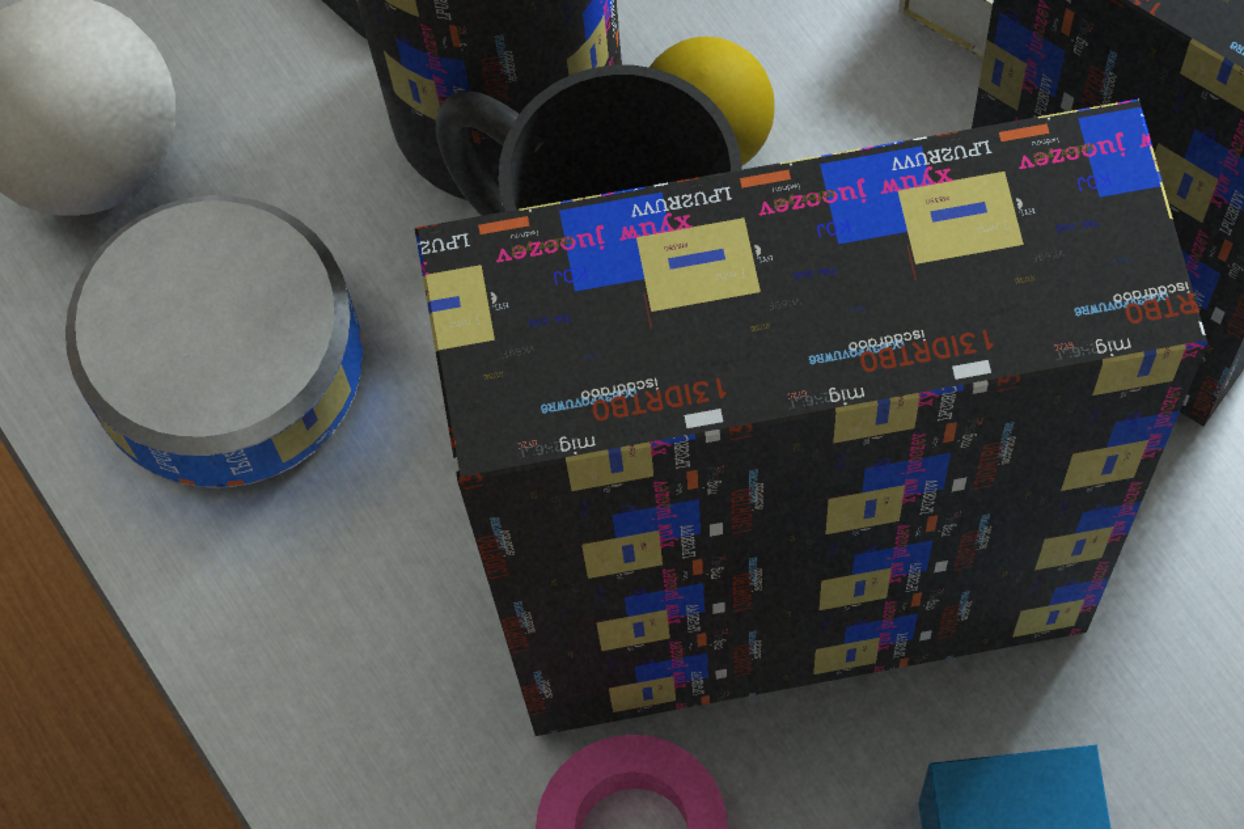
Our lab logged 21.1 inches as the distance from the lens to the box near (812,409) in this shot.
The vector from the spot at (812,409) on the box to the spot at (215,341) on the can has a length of 10.2 inches.
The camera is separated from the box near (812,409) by 21.1 inches.
